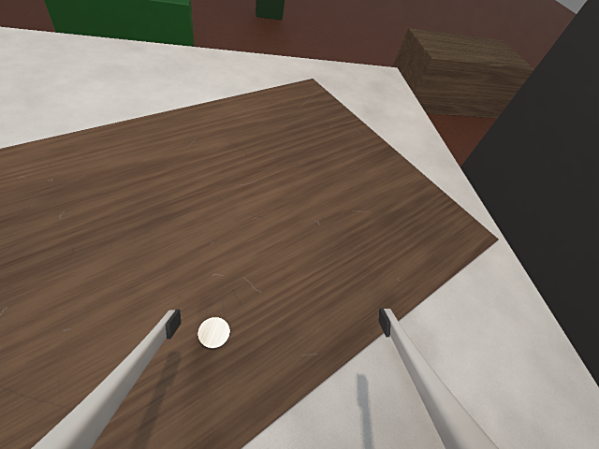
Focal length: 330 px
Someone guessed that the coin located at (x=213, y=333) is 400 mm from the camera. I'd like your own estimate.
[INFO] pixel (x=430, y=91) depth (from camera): 1909 mm
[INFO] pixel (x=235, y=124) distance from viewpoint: 334 mm
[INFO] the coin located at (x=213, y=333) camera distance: 205 mm
